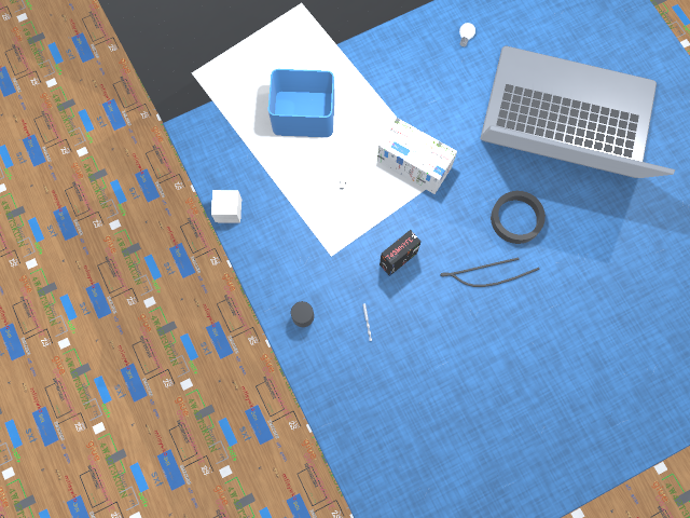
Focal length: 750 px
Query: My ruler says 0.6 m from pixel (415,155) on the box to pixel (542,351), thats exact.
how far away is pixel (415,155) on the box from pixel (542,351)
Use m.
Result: It's 0.6 m, as stated.
